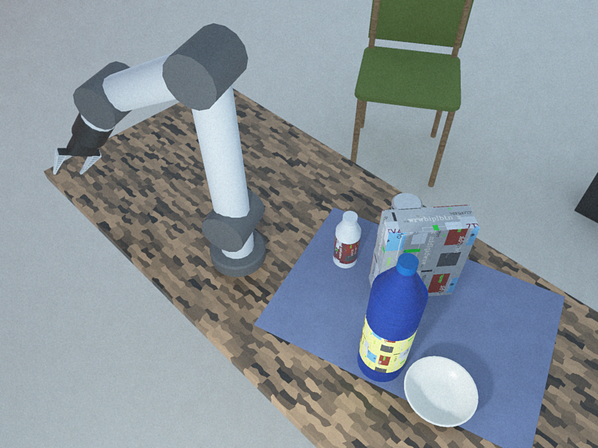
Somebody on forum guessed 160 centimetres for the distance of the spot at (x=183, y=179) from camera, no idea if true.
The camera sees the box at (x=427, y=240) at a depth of 90.7 centimetres.
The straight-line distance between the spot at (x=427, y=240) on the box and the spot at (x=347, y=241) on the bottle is 18.1 centimetres.
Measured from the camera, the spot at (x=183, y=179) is 128.1 centimetres away.
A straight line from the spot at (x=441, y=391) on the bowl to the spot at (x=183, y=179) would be 78.8 centimetres long.
